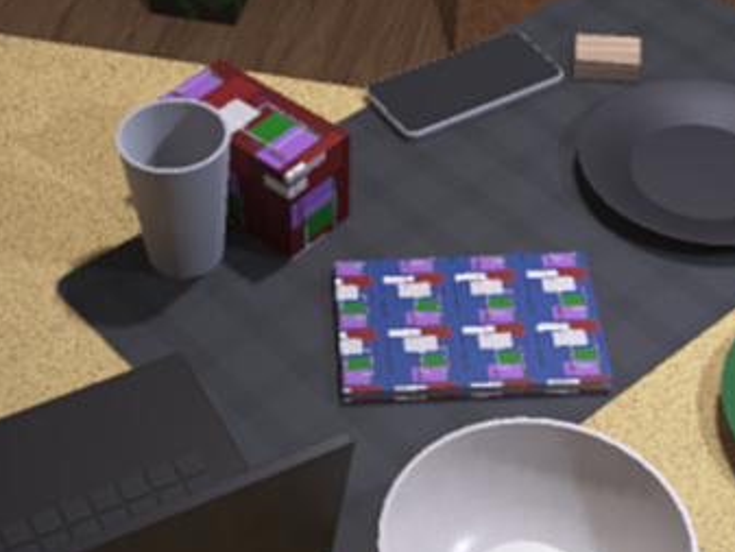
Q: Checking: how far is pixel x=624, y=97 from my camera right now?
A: ~117.5 cm.
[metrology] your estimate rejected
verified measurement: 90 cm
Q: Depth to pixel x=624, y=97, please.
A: 90 cm.
